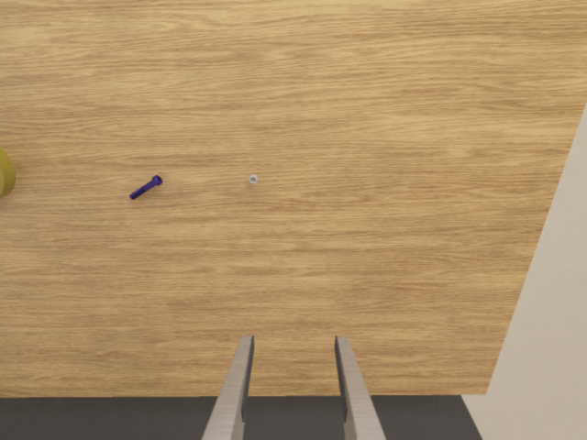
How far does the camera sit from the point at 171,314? 476 mm
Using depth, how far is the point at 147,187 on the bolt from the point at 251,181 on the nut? 127 mm
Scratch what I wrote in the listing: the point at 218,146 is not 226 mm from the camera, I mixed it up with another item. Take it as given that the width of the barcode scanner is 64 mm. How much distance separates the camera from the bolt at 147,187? 376 mm
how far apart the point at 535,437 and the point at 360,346 2083 mm
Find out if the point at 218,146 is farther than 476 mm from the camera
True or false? false
